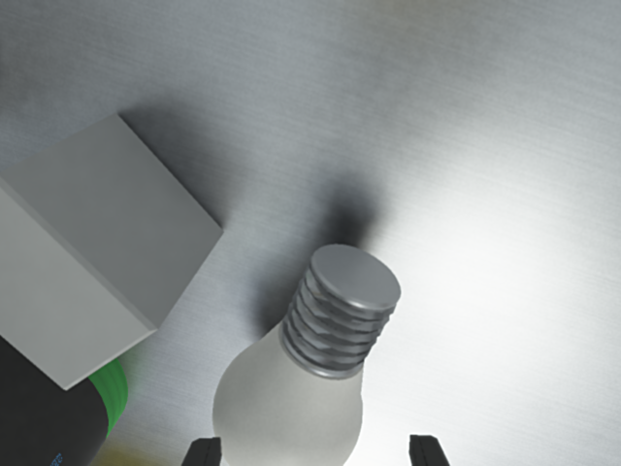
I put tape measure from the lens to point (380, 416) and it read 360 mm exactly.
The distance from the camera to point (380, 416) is 360 mm.
